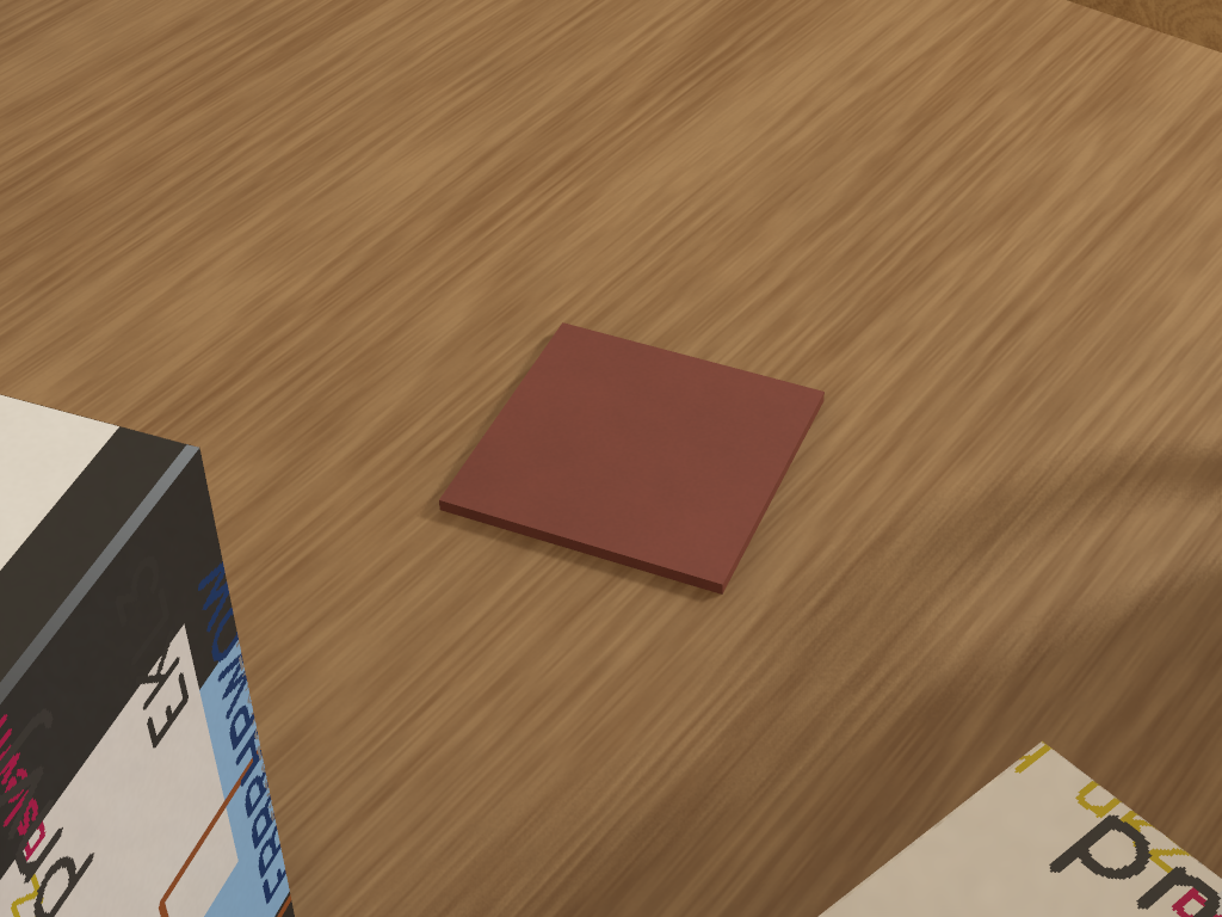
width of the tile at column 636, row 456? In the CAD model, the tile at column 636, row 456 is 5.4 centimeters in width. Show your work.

Physical span = 5.4 cm (from the question)
No estimate is needed, so the answer is 5.4 cm.
